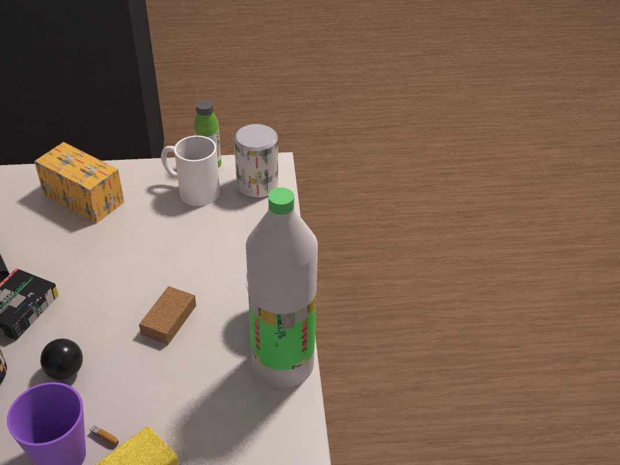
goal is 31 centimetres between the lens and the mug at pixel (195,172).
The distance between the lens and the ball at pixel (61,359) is 106 centimetres.
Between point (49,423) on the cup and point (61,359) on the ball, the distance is 9 centimetres.
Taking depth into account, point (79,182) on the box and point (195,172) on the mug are 19 centimetres apart.
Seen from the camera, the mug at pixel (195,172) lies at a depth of 131 centimetres.
